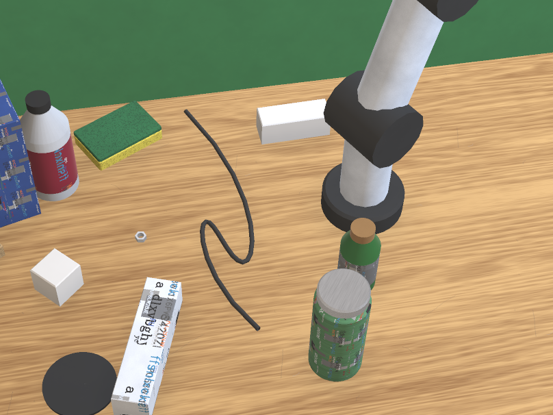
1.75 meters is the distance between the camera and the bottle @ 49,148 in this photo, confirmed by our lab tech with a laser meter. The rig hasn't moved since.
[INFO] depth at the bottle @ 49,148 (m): 1.75
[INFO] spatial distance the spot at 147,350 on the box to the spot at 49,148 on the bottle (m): 0.39
